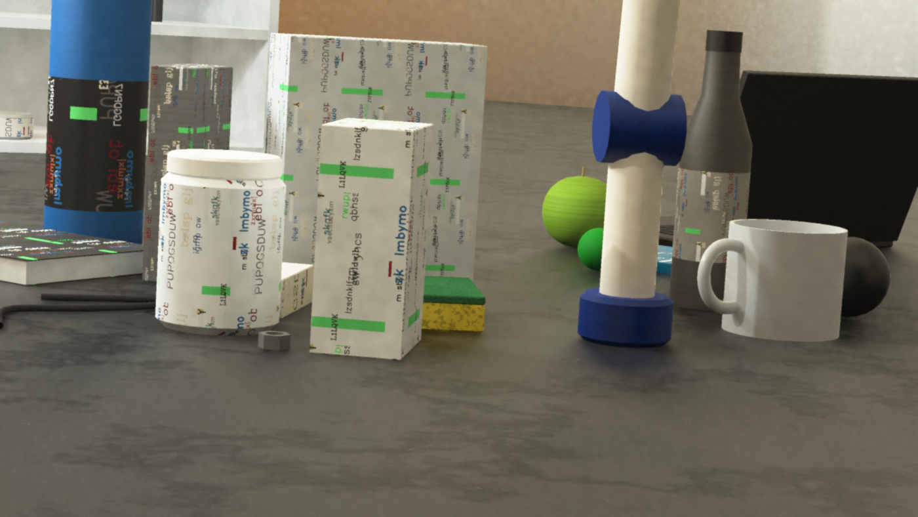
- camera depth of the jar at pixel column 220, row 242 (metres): 1.45
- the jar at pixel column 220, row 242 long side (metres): 0.13
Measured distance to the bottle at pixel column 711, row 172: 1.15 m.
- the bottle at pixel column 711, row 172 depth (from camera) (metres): 1.15
